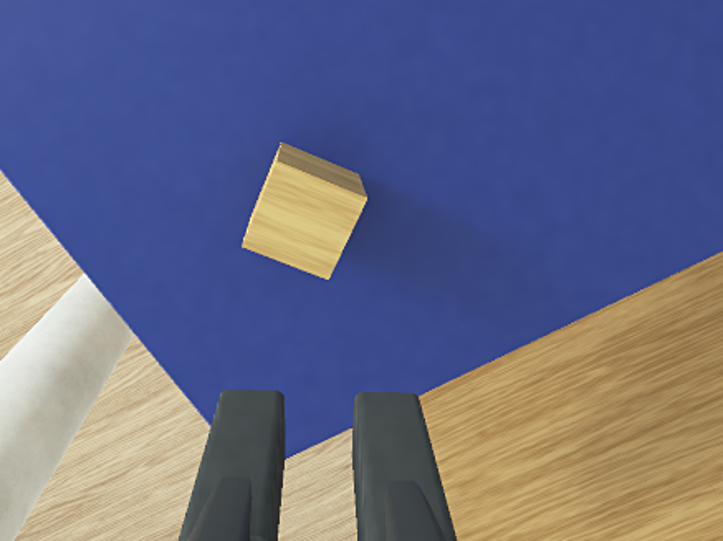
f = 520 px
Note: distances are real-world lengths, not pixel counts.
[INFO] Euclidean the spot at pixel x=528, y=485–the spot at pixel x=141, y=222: 40.6cm
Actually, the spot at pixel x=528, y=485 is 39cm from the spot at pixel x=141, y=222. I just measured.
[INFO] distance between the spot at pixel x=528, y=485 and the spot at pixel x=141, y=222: 39cm
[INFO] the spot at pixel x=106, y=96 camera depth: 15.4cm
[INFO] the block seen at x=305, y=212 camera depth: 14.8cm
